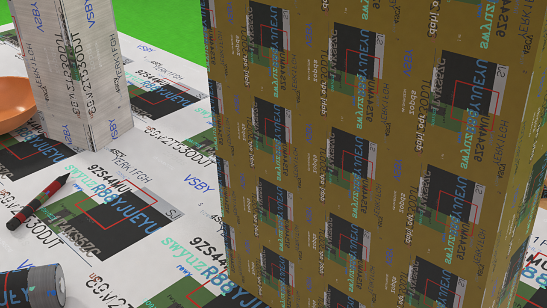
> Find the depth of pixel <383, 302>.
33.5 cm
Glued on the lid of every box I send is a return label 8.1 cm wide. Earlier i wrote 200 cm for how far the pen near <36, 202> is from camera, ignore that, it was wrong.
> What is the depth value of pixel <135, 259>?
47.5 cm
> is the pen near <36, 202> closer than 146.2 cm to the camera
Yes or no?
yes
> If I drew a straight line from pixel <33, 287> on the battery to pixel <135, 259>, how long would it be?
8.6 cm
